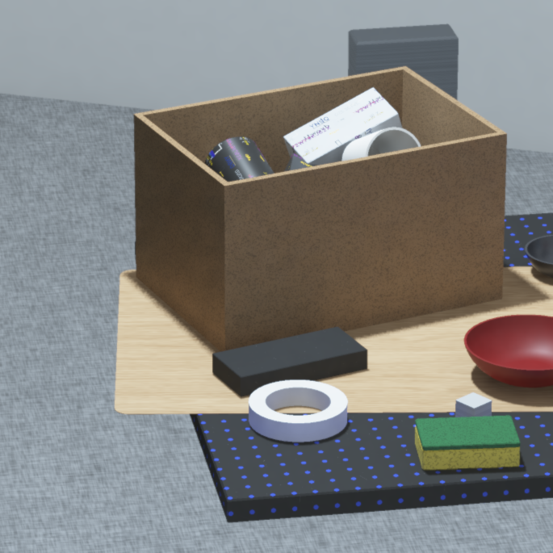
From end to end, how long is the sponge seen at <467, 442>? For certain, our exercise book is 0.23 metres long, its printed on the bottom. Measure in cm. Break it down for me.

Distance from the camera ≈ 407.9 cm
Opposite edges: (415, 444), (519, 441)
Size in the image = sqrt((519 - 415)^2 + (444 - 441)^2) = 104 px
Focal length ≈ 3640 px
Actual size = distance from the camera * size in the image / focal length = 407.9 * 104 / 3640 = 11.7 cm
